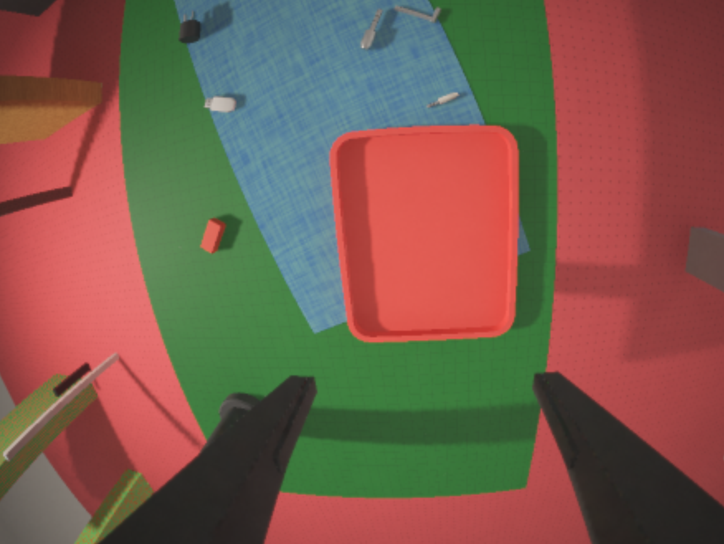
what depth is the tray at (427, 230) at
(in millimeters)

380 mm

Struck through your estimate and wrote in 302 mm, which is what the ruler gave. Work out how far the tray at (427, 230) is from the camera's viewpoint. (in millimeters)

302 mm

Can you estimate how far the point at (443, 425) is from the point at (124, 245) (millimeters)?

1301 mm

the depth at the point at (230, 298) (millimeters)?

360 mm

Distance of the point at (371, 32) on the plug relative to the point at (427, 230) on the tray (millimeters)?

184 mm

